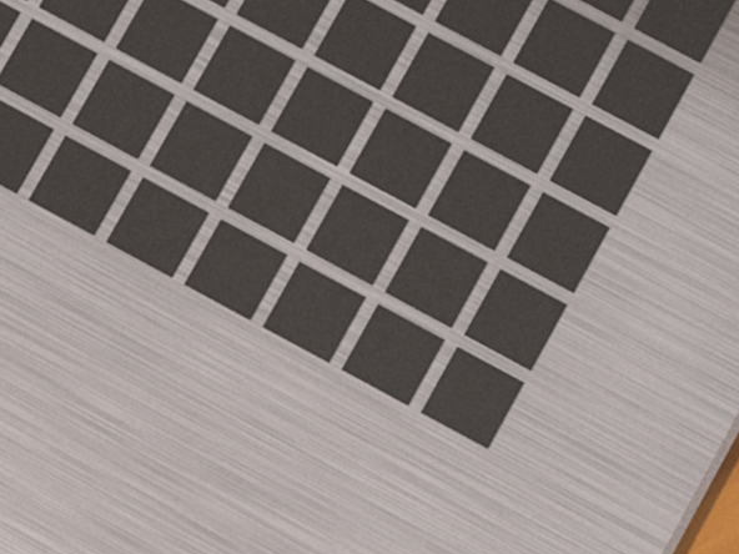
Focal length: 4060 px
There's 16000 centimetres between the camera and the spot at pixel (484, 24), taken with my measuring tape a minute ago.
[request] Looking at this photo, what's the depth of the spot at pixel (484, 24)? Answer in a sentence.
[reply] That 16000 centimetres doesn't fit this picture. I'd estimate 87 centimetres.
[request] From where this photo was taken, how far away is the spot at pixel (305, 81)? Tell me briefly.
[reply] Estimated at 86.8 centimetres.
